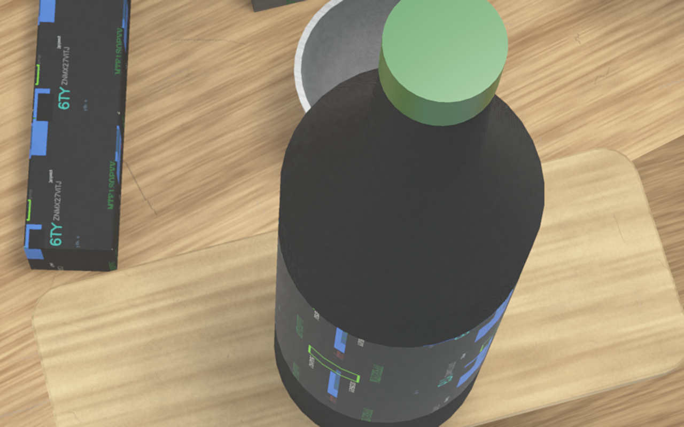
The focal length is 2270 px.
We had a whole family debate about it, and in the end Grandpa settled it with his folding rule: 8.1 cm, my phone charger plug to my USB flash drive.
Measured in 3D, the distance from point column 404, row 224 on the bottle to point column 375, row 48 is 47.4 cm.
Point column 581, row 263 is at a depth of 83.9 cm.
